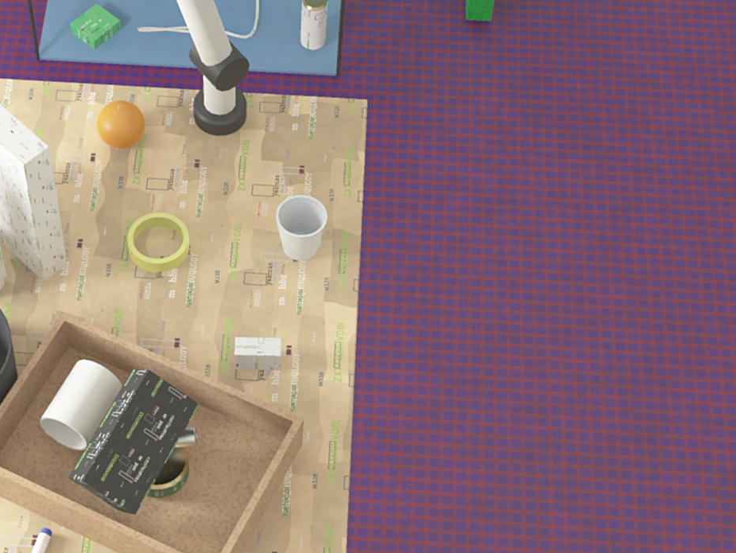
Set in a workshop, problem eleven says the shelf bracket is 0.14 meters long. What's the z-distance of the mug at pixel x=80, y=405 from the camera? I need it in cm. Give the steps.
Actual size: about 12.4 cm
Edges: (58, 441), (104, 367)
Size in pixels = sqrt((104 - 58)^2 + (441 - 367)^2) = 87 px
Focal length: about 1750 px
Distance from the camera = focal length * actual size / size in pixels = 1750 * 12.4 / 87 = 249.4 cm
